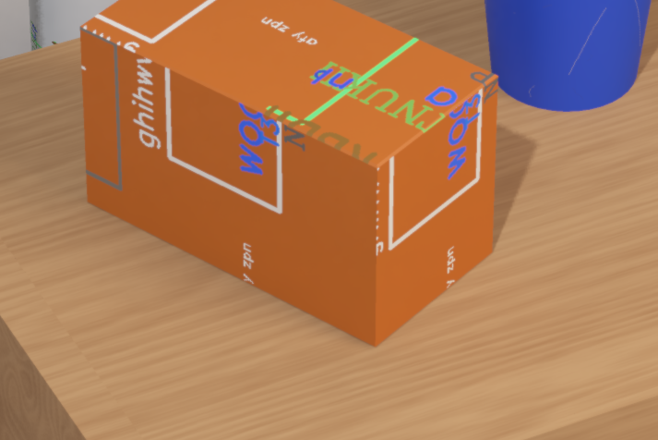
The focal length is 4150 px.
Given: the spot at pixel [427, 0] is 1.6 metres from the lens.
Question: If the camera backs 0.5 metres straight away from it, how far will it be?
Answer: It works out to 2.1 metres.

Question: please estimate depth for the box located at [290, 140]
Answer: That's 1.4 metres.

